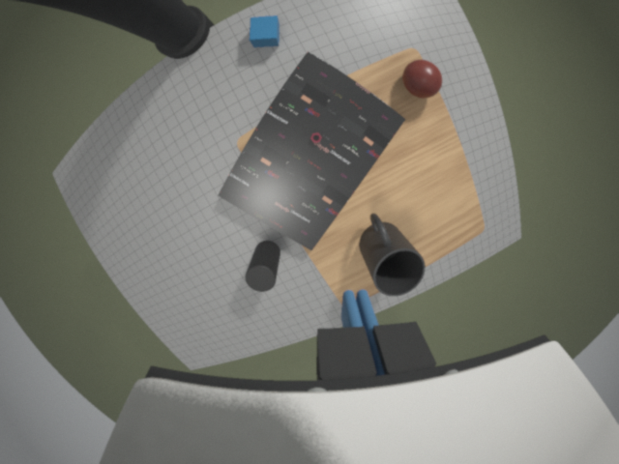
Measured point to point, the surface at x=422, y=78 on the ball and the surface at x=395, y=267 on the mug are 29 centimetres apart.
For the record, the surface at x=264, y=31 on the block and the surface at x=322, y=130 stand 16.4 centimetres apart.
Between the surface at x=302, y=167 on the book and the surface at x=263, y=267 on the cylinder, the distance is 14.7 centimetres.
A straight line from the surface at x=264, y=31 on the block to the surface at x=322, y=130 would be 16.4 centimetres long.
